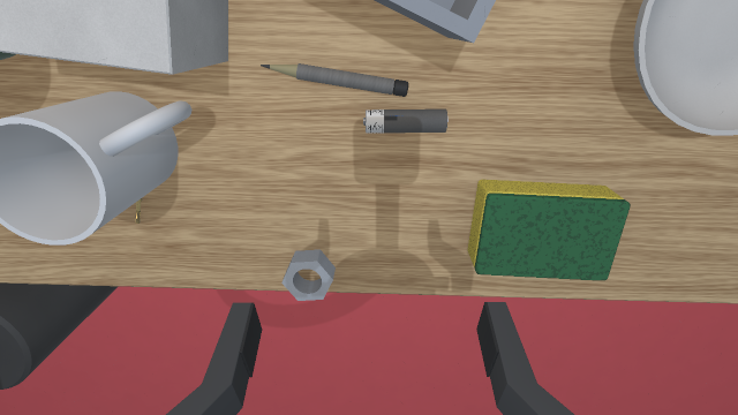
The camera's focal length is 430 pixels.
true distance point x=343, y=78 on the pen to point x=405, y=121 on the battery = 45 millimeters.
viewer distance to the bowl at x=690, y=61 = 250 millimeters.
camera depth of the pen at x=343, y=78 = 254 millimeters.
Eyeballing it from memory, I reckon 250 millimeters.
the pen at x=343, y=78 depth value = 254 millimeters.
